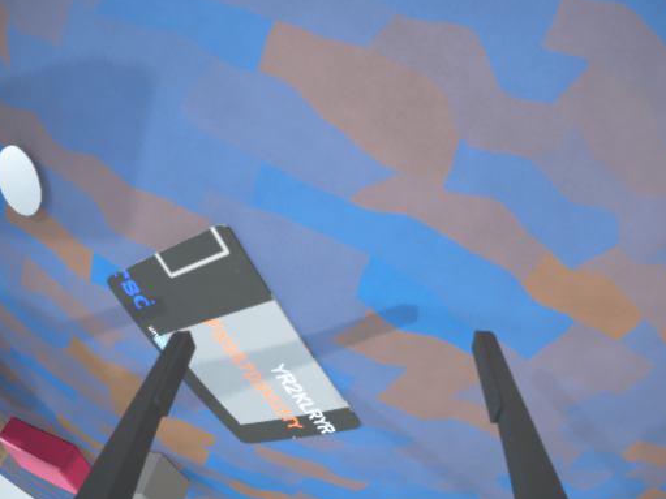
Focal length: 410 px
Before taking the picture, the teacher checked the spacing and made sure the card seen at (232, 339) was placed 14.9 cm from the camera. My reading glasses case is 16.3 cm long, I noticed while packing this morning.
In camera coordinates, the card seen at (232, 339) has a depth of 14.9 cm.
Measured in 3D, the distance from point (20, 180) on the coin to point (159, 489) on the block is 18.1 cm.
